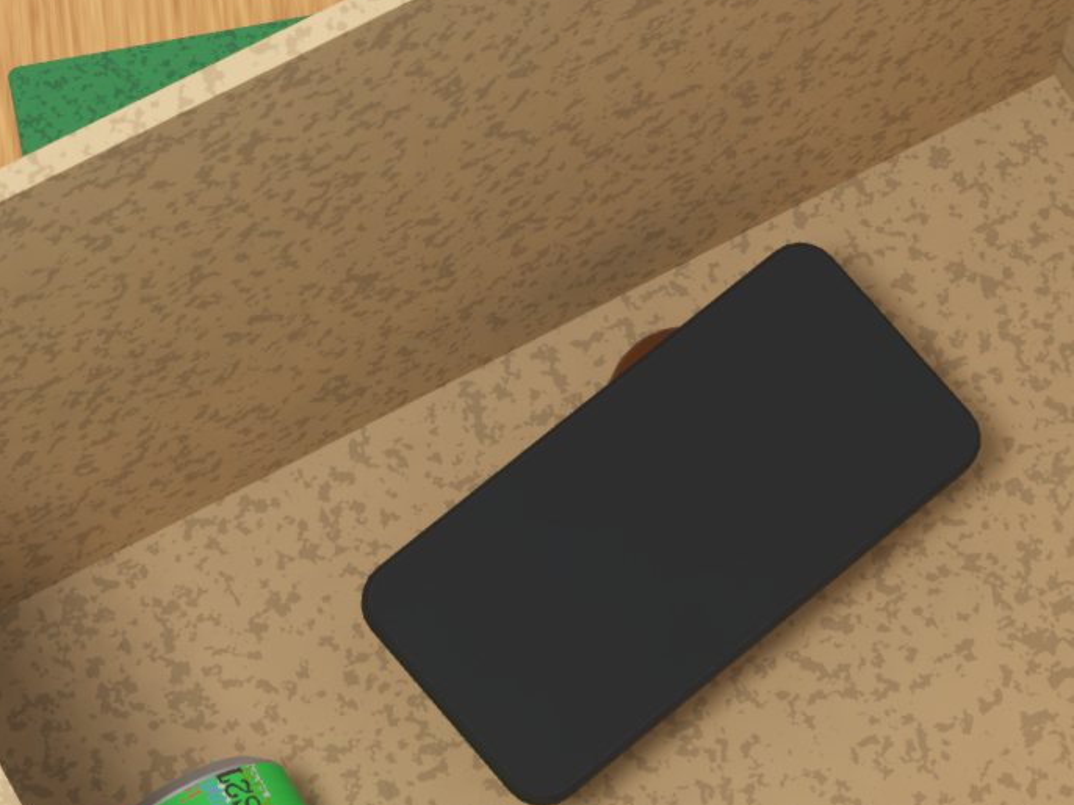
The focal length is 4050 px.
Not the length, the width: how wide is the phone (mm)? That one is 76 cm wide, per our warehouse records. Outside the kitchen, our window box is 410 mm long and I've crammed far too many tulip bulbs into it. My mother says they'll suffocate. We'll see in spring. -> Roughly 76 mm. The 76 cm figure must have the wrong number or unit.
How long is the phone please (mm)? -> My estimate is 158 mm.
